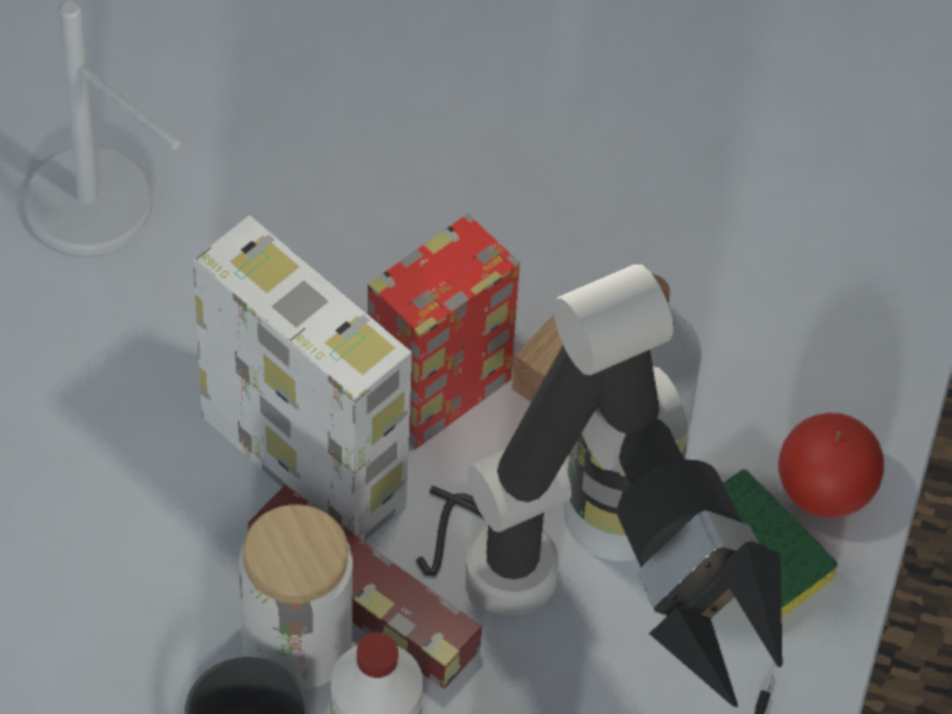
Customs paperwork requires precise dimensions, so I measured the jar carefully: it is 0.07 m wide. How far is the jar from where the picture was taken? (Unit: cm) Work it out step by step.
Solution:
True size ≈ 7.0 cm, as given
Endpoints: (241, 597), (351, 597)
Size in pixels = 351 − 241 = 110 px
Focal length ≈ 3590 px
Distance = focal length × true size / size in pixels = 3590 × 7.0 / 110 = 228.5 cm
